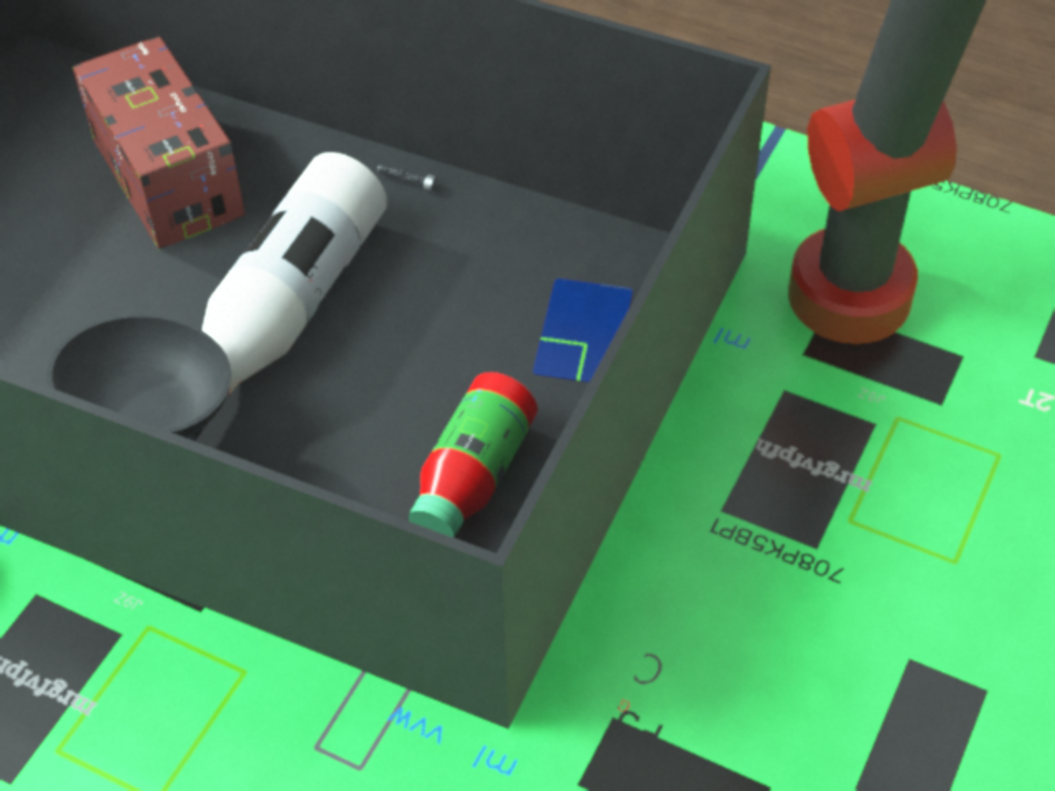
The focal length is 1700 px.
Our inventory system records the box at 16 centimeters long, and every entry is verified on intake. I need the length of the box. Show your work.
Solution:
Actual size = 16.0 cm, as given
Answer: 16.0 cm
